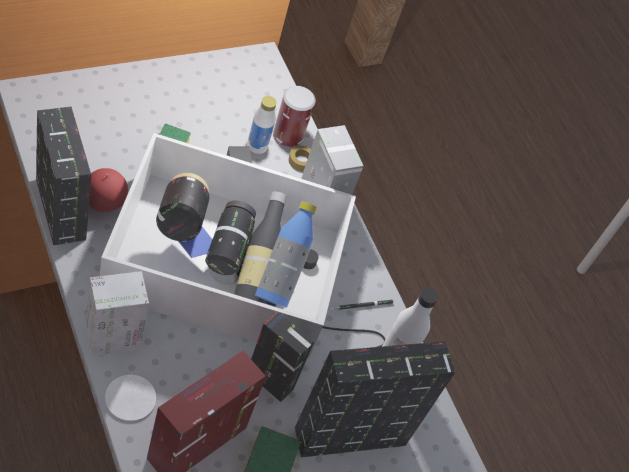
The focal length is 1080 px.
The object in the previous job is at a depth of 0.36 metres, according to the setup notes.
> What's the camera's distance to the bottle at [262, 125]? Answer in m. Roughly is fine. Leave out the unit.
2.2
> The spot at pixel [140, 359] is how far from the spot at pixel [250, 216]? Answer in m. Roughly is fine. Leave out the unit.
0.3
